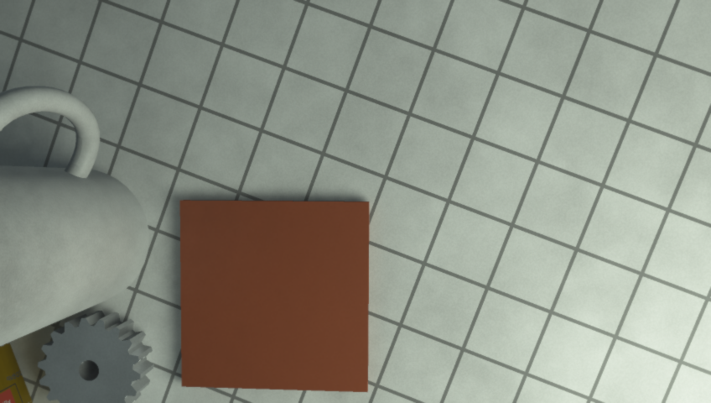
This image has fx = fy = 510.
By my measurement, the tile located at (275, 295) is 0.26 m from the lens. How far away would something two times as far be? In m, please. 0.52
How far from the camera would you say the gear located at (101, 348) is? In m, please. 0.26
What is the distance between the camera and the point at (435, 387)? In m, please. 0.26
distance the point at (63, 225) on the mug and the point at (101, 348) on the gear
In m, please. 0.09
